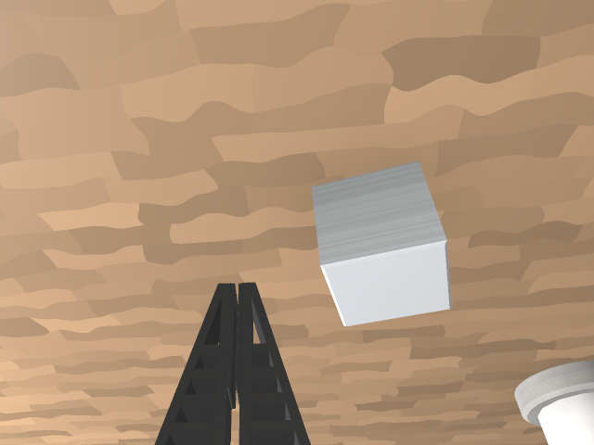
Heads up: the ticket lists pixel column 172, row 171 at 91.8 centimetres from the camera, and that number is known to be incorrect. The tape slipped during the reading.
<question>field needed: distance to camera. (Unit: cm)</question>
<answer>22.1 centimetres</answer>
